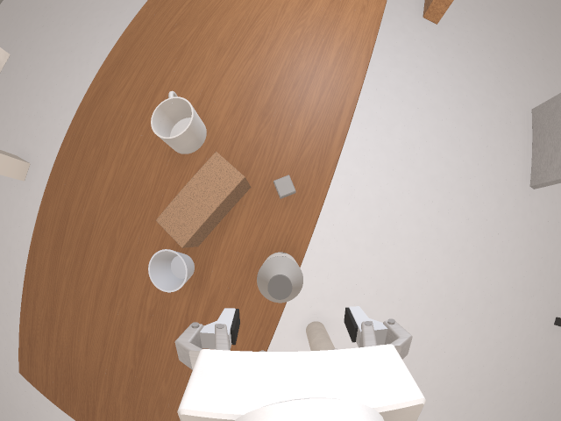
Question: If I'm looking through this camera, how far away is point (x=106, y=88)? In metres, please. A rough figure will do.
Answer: About 0.57 meters

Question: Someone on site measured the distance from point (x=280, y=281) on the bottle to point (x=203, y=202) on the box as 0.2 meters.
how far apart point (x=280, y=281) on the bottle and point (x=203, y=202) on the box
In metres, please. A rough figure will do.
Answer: 0.2 meters

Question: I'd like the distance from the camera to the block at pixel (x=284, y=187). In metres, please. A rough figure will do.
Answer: About 0.52 meters

